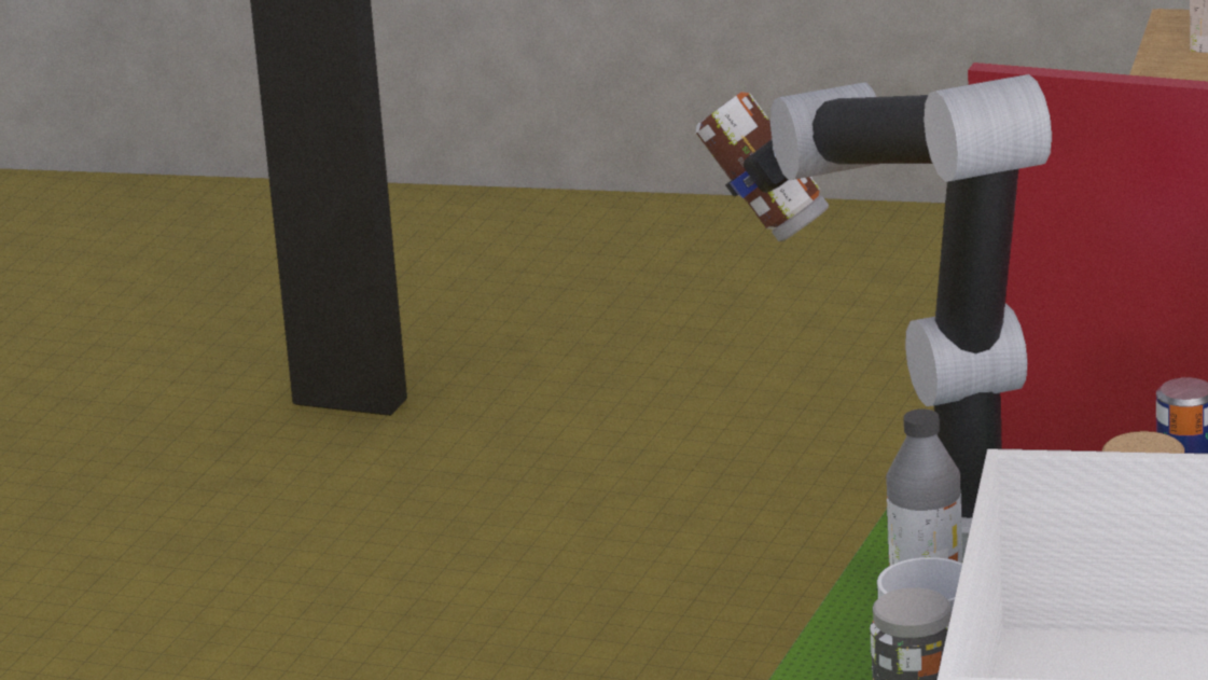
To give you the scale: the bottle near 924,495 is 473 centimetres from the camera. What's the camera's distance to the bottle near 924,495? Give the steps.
Depth = 473.0 cm (given)
No estimate is needed, so the answer is 473.0 cm.
